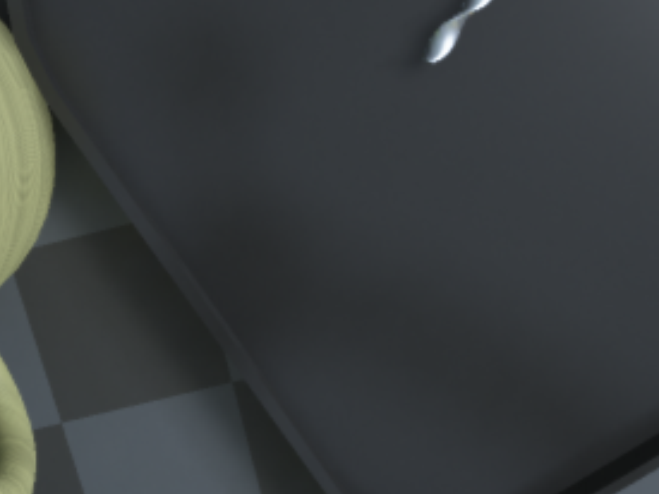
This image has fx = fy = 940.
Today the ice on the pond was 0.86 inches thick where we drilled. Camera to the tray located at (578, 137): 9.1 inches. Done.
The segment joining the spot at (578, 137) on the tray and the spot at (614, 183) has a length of 0.6 inches.
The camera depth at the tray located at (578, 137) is 9.1 inches.
